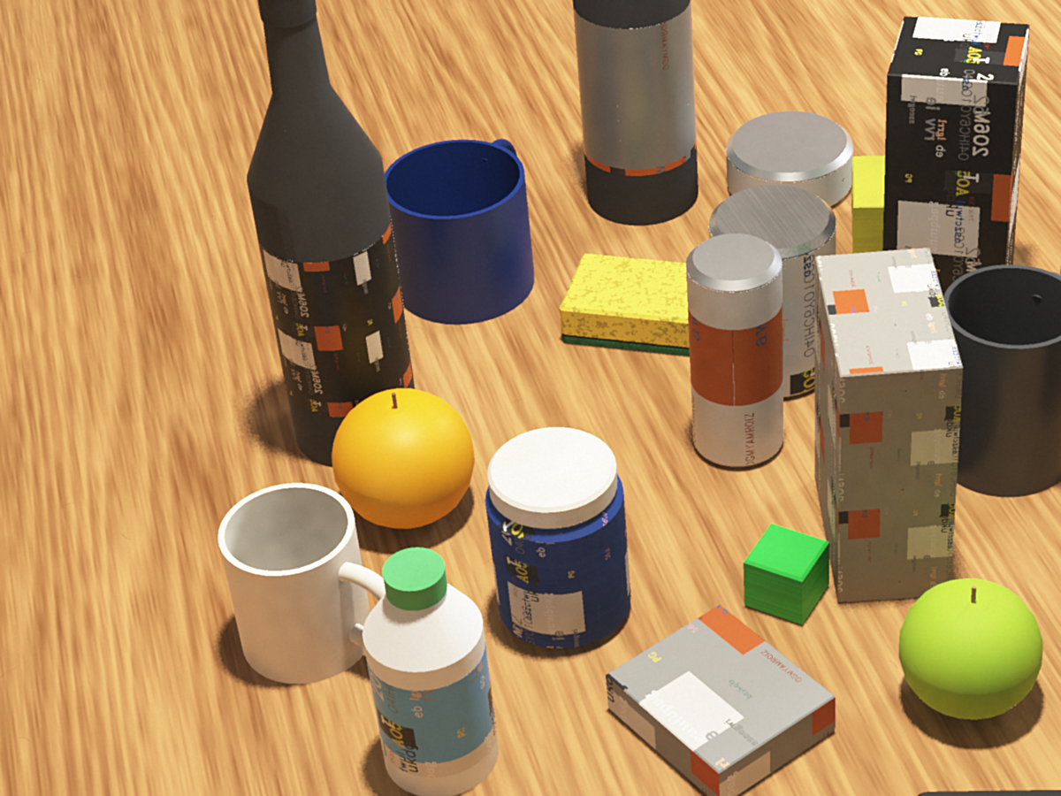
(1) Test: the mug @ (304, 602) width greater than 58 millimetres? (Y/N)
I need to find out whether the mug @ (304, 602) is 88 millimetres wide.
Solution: Y
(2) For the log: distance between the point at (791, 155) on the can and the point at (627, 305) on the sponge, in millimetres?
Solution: 187 millimetres
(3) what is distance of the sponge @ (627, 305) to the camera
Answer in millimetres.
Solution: 1378 millimetres
